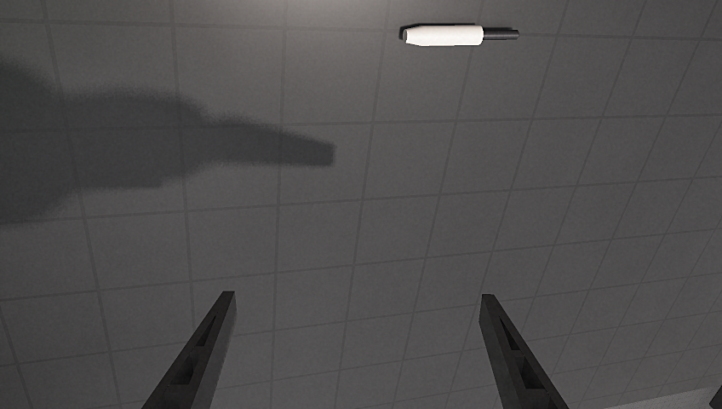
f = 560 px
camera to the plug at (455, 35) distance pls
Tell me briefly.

Depth: 8.8 inches.

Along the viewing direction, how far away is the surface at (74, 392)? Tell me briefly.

Roughly 11.1 inches.

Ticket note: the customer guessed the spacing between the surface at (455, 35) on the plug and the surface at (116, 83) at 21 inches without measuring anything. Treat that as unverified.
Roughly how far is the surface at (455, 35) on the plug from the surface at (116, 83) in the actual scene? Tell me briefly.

Close to 5.1 inches.

